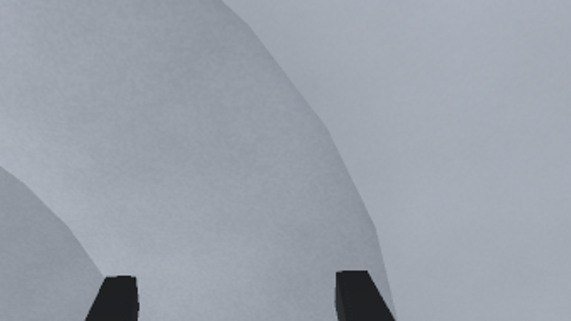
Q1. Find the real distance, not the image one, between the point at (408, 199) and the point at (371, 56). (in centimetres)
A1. 3.2

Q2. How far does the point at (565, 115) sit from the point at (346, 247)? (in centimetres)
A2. 4.8

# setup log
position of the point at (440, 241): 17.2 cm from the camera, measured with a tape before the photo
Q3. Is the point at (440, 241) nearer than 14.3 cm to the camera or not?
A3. No.

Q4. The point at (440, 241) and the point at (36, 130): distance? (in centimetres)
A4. 8.8

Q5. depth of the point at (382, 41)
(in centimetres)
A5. 14.6

